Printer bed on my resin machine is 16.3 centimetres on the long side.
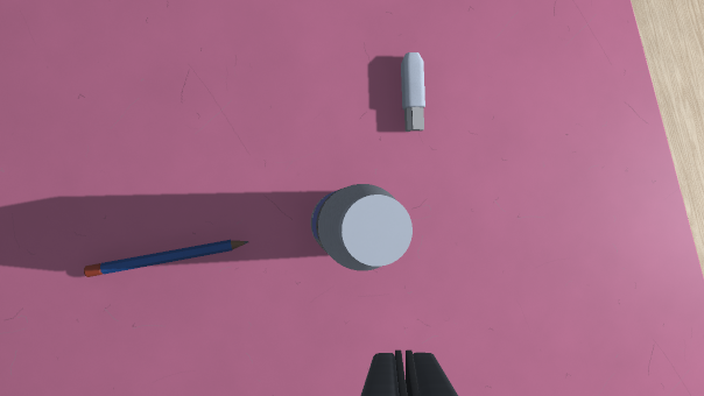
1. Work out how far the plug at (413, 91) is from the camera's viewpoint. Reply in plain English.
About 34.6 centimetres.
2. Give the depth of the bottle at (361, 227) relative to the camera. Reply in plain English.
Close to 22 centimetres.
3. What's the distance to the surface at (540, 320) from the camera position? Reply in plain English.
About 36.9 centimetres from the camera.
